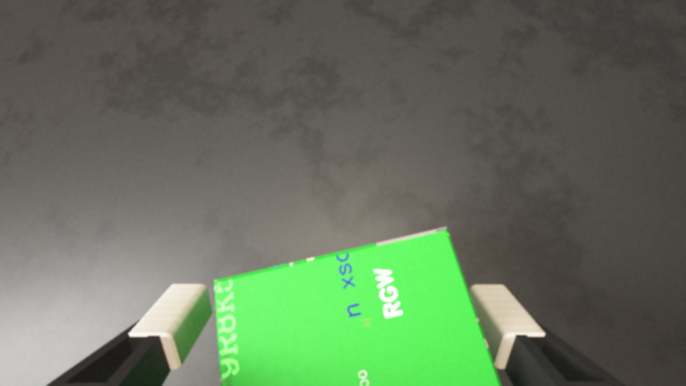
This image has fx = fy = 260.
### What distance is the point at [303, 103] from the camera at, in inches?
5 inches

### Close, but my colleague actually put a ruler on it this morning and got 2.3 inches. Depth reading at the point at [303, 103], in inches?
2.3 inches

